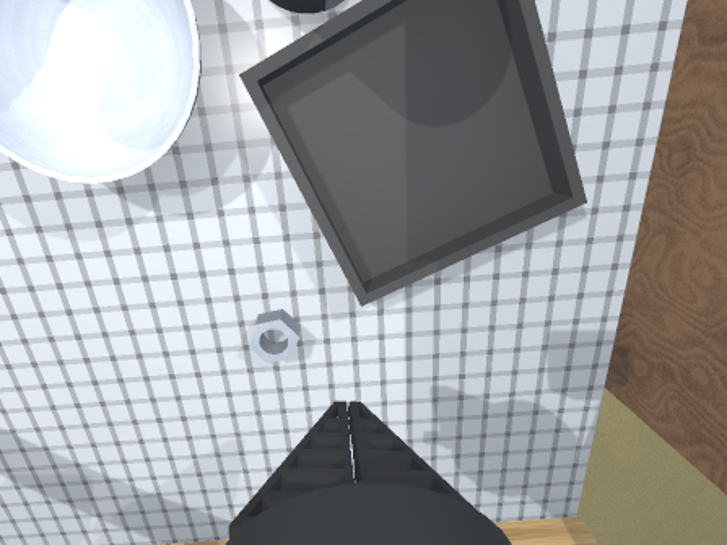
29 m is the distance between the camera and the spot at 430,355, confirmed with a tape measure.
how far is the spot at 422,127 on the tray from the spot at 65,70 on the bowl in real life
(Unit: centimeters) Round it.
Roughly 21 centimetres.
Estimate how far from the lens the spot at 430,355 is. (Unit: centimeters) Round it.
Roughly 29 centimetres. The 29 m figure must have the wrong number or unit.
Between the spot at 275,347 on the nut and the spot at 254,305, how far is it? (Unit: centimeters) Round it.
Roughly 4 centimetres.
